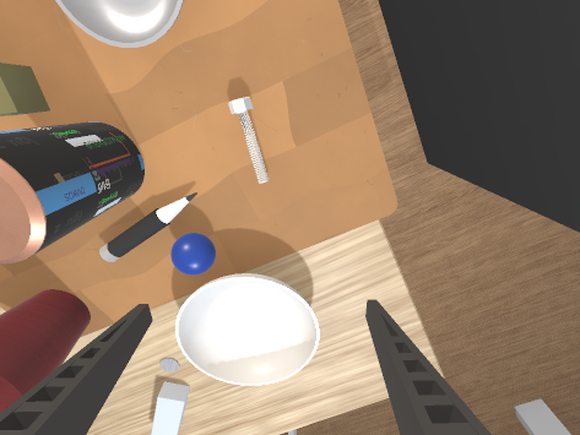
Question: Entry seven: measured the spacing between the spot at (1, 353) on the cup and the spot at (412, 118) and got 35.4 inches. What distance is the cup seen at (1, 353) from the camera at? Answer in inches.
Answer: Roughly 7.4 inches

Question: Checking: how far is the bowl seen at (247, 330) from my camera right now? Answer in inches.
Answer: Roughly 10.6 inches

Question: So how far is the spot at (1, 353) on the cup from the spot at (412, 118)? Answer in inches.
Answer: 35.4 inches

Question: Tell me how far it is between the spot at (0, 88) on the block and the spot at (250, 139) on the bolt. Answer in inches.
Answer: Roughly 5.6 inches

